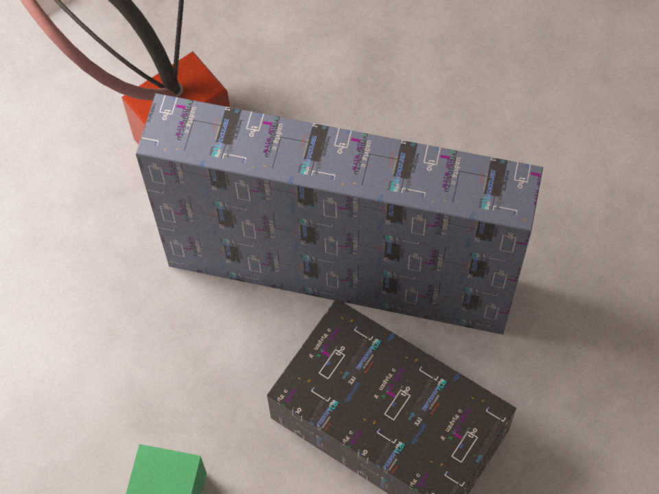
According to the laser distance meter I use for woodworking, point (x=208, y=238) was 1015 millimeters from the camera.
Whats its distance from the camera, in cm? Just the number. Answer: 101.5
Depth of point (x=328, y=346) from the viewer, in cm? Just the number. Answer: 99.4
